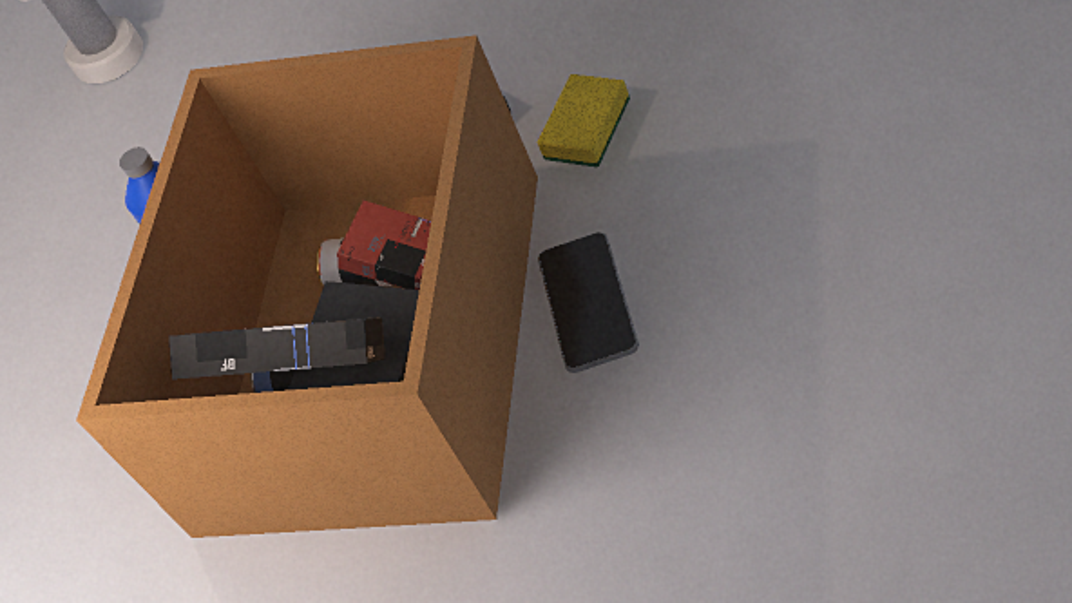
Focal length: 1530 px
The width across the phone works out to 8cm.
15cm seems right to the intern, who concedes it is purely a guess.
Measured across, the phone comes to 8cm.
